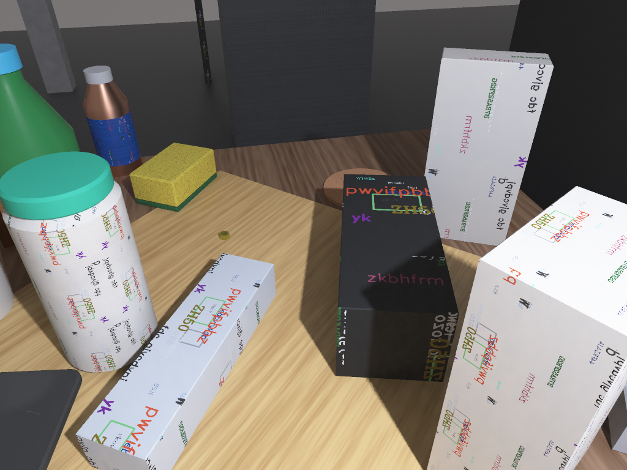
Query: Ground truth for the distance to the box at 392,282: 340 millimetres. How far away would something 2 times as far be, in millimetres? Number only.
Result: 680
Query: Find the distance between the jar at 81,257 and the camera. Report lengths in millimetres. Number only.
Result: 300
